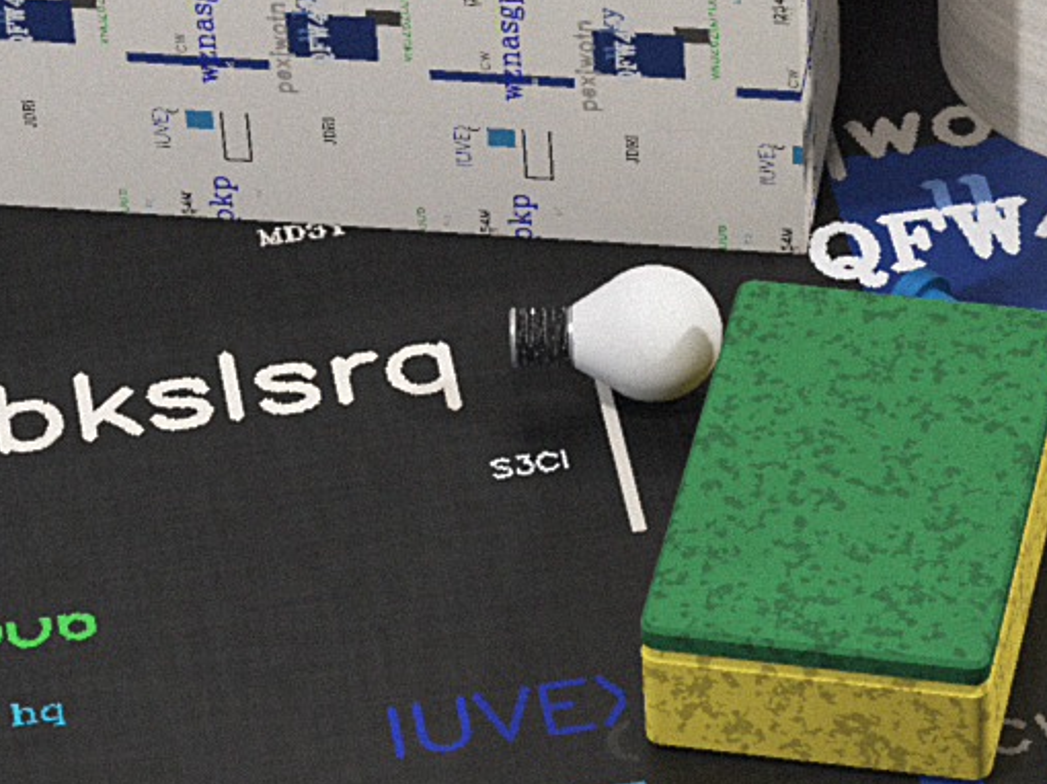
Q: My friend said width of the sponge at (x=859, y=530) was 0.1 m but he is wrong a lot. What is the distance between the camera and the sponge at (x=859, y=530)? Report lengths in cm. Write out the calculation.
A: Real size: about 6.7 cm
Edge pixels: (680, 486), (1038, 569)
Size in pixels = sqrt((1038 - 680)^2 + (569 - 486)^2) = 367 px
Focal length: about 6770 px
Depth = focal length * real size / size in pixels = 6770 * 6.7 / 367 = 123.6 cm
